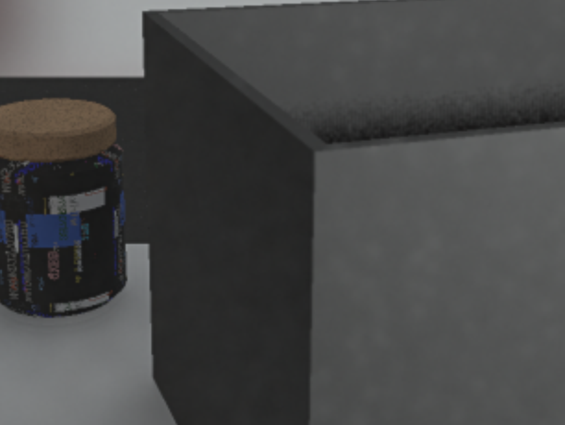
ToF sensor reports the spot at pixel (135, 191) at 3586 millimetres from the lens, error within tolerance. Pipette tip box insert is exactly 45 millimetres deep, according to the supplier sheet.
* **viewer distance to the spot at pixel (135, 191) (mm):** 3586
